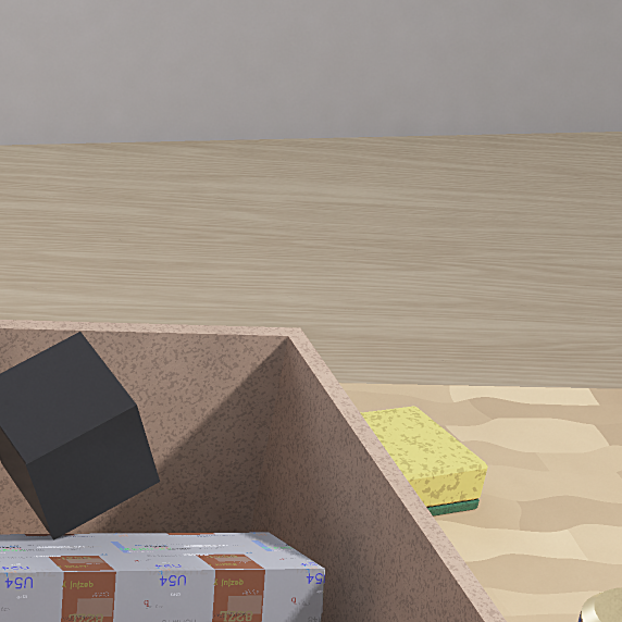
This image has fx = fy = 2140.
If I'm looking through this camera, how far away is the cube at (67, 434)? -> 35.5 in
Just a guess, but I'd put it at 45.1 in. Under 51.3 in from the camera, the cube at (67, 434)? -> yes
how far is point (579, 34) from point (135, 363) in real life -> 120.5 in
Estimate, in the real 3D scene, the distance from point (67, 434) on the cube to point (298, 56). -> 111.4 in
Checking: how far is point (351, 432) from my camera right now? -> 38 in
